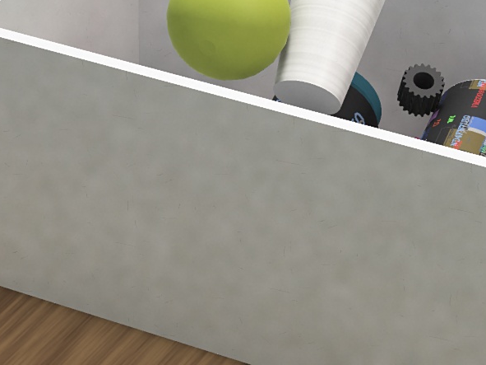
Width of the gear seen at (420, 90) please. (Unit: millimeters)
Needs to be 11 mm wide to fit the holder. Approx. 28 mm.
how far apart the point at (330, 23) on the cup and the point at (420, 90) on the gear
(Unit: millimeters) Approx. 97 mm.
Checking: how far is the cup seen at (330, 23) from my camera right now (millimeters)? Approx. 1095 mm.
